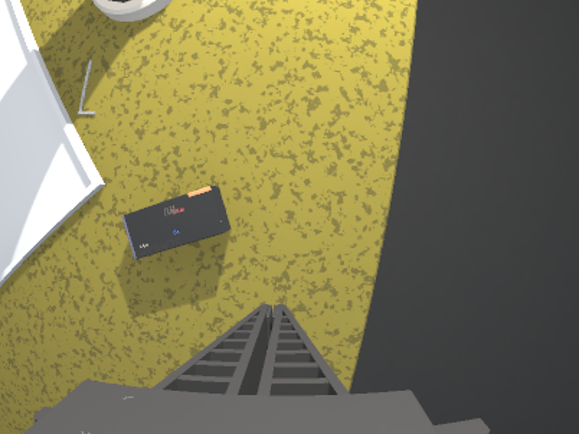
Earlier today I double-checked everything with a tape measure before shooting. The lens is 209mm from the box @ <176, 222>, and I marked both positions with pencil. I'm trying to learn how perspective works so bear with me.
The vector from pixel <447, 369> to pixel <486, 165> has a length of 677mm.
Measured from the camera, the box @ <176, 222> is 209mm away.
